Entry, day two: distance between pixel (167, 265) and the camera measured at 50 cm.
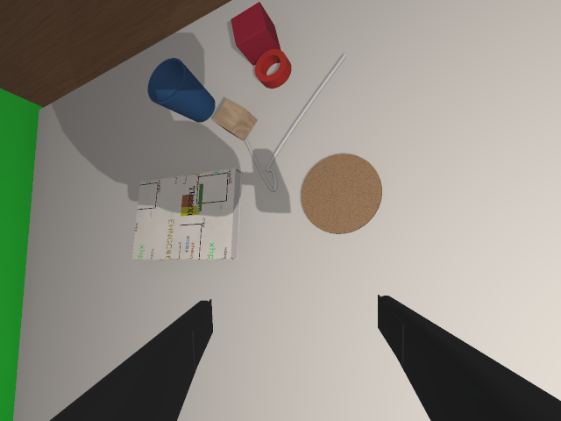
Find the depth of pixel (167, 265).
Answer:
50 cm
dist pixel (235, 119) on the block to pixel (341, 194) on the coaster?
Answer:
~18.2 cm
